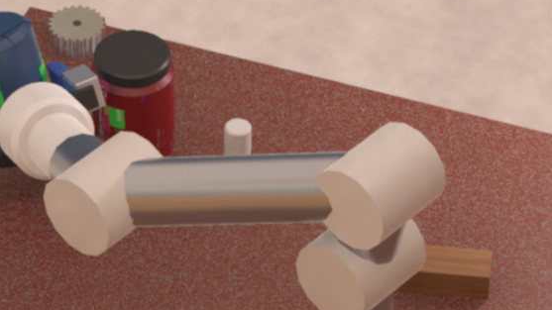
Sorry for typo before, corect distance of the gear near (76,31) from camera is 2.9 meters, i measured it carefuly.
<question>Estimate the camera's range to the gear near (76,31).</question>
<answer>2.9 meters</answer>
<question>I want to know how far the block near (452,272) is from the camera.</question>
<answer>approximately 2.67 meters</answer>
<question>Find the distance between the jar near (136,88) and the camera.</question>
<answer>approximately 2.74 meters</answer>
